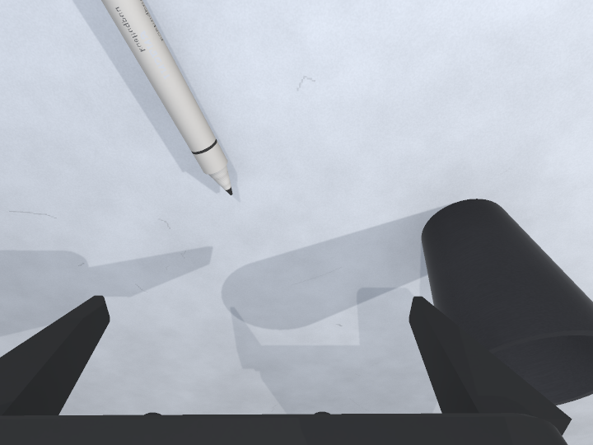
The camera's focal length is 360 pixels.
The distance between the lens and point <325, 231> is 20.2 cm.
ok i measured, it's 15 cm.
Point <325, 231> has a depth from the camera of 15 cm.
